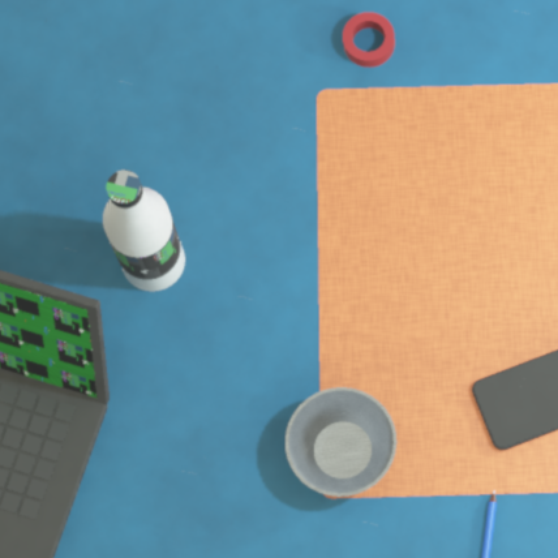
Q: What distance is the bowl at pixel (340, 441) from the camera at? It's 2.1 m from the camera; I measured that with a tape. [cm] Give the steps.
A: Depth ~ 210.0 cm (your figure)
No estimate is needed, so the answer is 210.0 cm.
